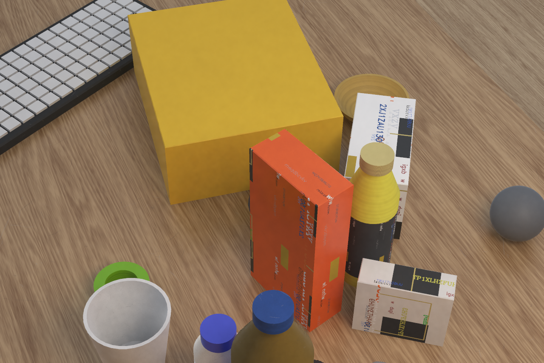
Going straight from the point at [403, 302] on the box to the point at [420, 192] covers 20 centimeters.
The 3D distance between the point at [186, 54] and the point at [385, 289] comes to 37 centimeters.
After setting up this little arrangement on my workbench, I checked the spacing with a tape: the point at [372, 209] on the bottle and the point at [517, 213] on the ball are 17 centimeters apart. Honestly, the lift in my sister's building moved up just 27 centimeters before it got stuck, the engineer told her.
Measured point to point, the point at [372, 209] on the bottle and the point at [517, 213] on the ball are 17 centimeters apart.
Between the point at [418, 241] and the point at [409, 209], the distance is 4 centimeters.
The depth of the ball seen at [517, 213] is 90 centimeters.
